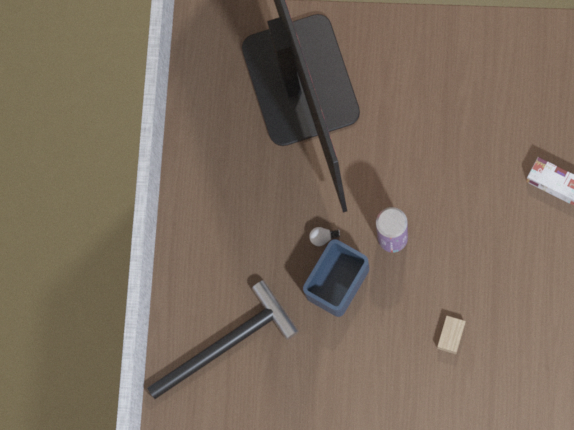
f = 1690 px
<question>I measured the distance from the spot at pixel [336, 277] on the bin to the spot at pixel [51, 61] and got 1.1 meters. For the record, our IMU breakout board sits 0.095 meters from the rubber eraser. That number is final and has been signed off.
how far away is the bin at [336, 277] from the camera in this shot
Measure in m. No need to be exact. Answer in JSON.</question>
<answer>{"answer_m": 2.4}</answer>
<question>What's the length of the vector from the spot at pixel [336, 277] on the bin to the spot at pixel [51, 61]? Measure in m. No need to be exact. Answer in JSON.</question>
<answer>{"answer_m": 1.1}</answer>
